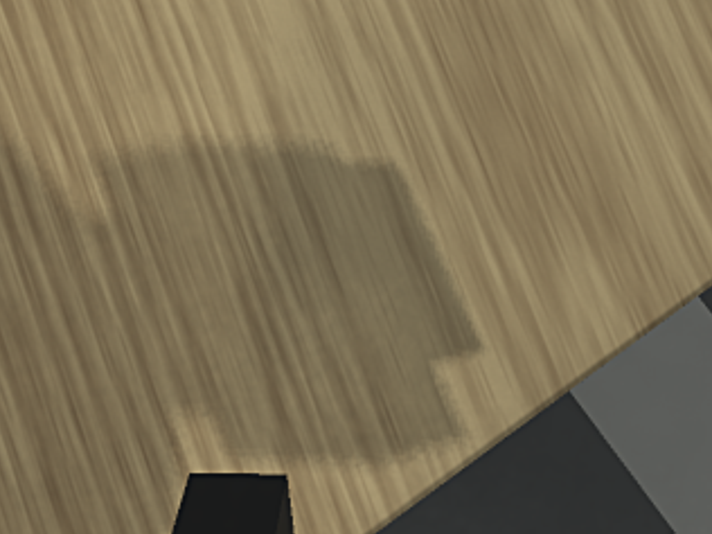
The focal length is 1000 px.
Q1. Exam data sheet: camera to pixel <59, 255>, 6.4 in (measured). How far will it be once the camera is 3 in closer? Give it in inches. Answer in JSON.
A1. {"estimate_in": 3.4}

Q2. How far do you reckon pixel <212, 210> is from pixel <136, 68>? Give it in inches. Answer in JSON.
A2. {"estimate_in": 1}

